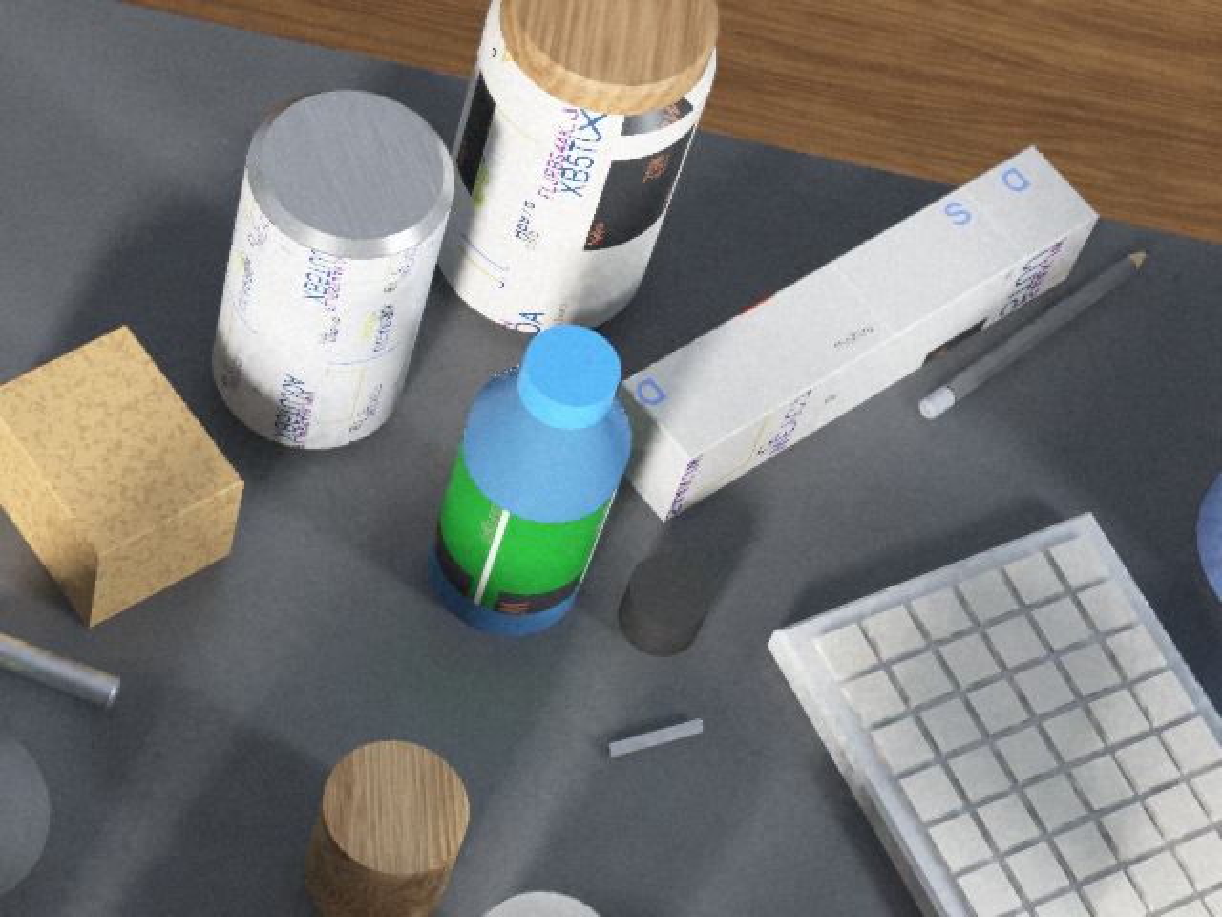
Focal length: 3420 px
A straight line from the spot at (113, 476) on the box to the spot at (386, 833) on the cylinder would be 14.8 centimeters long.
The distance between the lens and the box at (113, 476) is 108.8 centimeters.
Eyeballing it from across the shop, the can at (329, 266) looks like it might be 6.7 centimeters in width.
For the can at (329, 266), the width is 6.4 centimeters.
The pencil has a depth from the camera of 124 centimeters.
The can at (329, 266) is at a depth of 106.8 centimeters.
